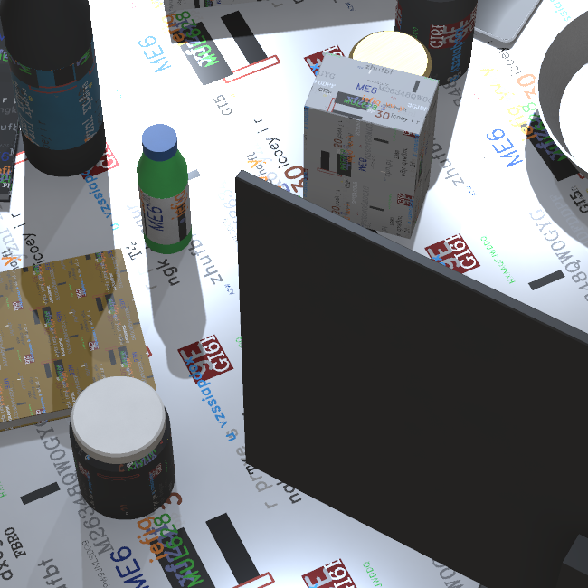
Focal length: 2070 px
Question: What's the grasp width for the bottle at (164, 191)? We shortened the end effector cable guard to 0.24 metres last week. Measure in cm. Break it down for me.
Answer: Depth ≈ 179.3 cm
Edge pixels: (138, 191), (188, 186)
Size in pixels = √((188 - 138)² + (191 - 186)²) = 50 px
Actual size = depth × size in pixels / focal length = 179.3 × 50 / 2070 = 4.3 cm
